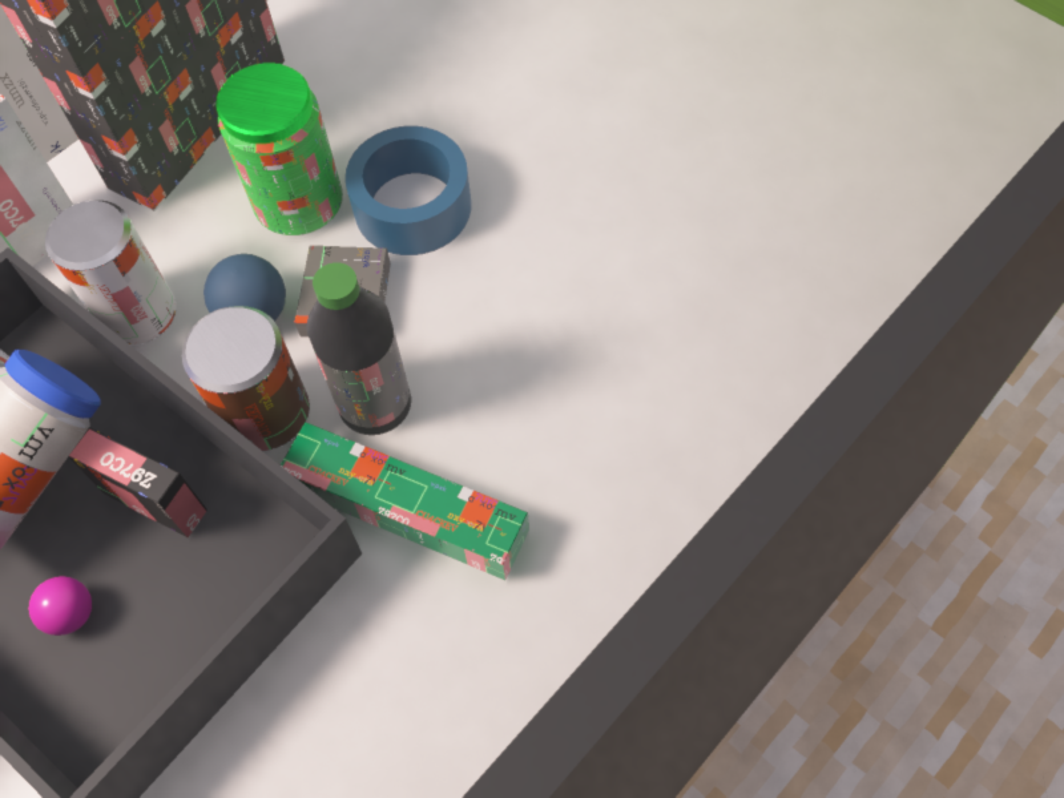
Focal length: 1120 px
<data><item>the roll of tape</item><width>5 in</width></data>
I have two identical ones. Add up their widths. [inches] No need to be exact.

It works out to 10 in.

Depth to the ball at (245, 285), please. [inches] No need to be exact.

Depth: 44 in.

